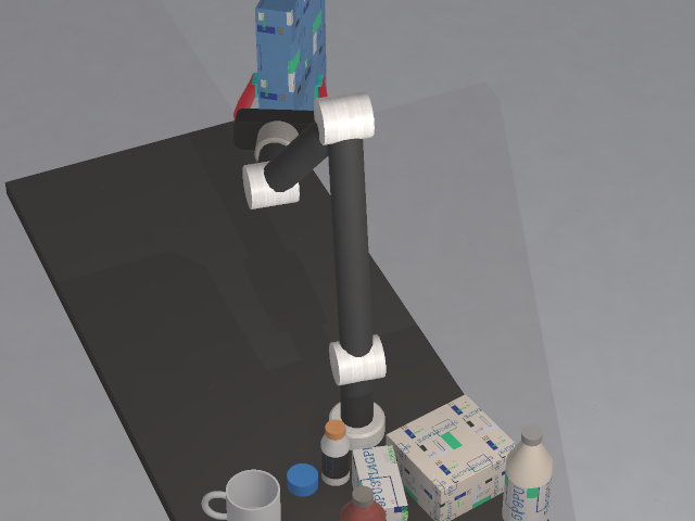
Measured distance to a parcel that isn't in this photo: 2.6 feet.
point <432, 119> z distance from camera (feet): 16
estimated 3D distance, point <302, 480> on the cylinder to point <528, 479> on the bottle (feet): 1.2
